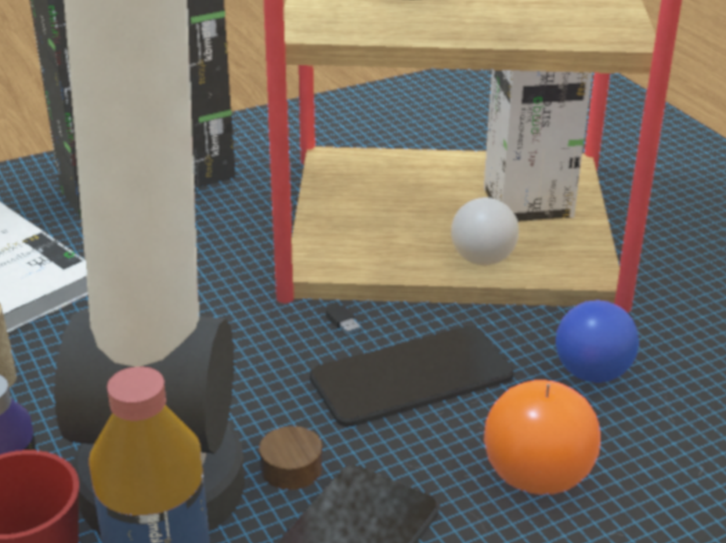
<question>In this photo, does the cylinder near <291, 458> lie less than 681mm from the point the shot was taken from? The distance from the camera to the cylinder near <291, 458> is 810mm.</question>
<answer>no</answer>
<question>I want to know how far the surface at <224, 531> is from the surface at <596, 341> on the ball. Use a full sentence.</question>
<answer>The distance from the surface at <596, 341> on the ball to the surface at <224, 531> is 303mm.</answer>
